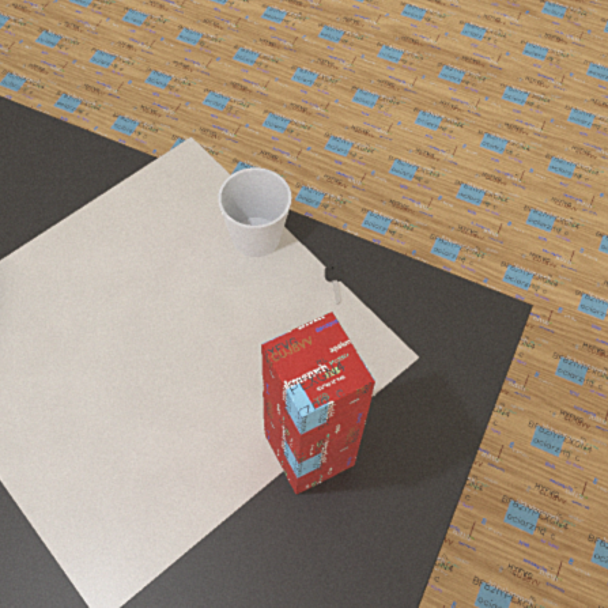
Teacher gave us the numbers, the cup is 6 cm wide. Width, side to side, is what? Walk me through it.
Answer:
Actual span = 6.0 cm (your figure)
No estimate is needed, so the answer is 6.0 cm.
